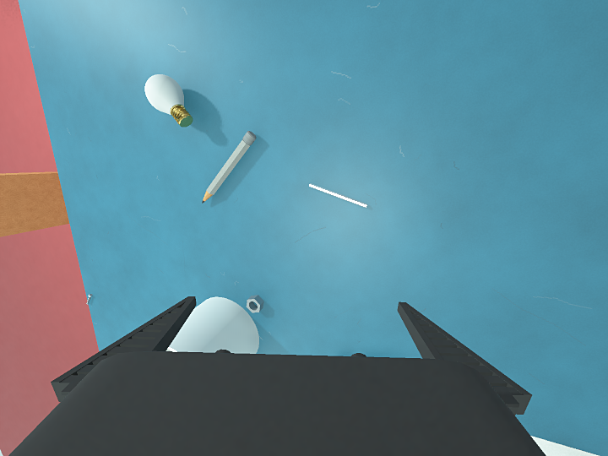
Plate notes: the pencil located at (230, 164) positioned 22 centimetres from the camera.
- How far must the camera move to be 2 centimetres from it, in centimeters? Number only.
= 20
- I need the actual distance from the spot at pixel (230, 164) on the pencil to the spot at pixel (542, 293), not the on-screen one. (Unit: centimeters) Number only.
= 26.5
